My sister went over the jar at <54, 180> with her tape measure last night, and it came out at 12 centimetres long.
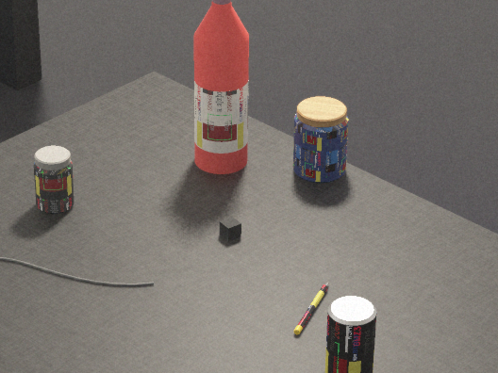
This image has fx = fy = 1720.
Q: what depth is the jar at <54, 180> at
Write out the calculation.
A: Actual size: about 12.0 cm, as given
Edge pixels: (52, 146), (55, 212)
Size in pixels = sqrt((55 - 52)^2 + (212 - 146)^2) = 66 px
Distance = focal length * actual size / size in pixels = 1720 * 12.0 / 66 = 312.7 cm
